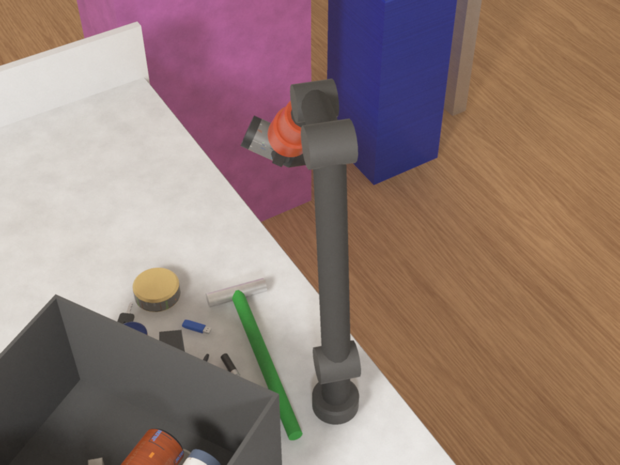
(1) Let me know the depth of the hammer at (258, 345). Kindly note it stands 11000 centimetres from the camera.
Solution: I think there's been a mix-up: it looks like 168 centimetres, not 11000 centimetres.
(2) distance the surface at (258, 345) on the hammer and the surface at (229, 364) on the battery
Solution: 6 centimetres.
